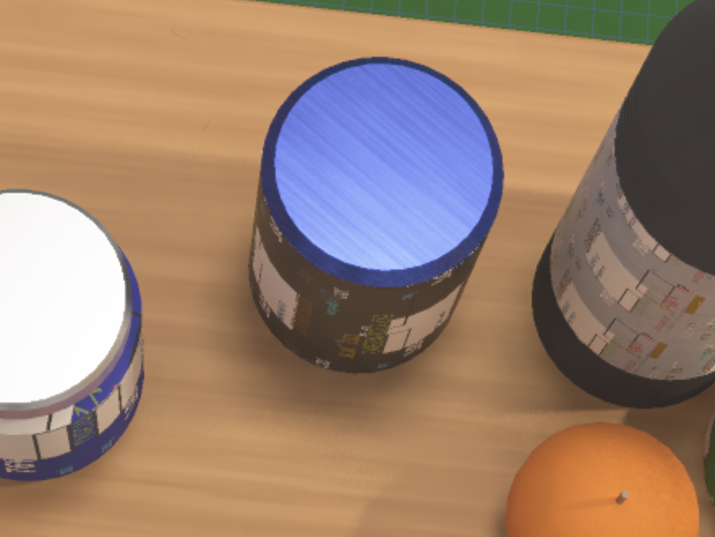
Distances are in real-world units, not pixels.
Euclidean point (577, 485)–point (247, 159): 17.3 centimetres
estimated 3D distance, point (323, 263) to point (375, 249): 1.6 centimetres
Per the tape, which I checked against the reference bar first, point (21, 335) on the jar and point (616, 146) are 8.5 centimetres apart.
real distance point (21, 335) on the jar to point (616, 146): 8.5 centimetres
